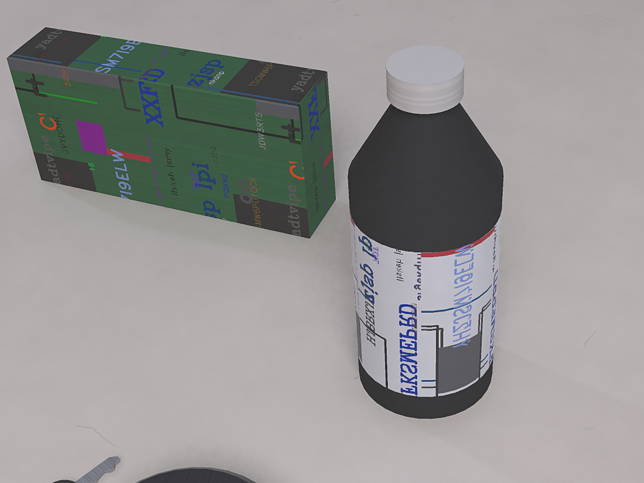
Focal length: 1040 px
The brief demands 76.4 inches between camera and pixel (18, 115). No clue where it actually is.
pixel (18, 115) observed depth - 28.1 inches
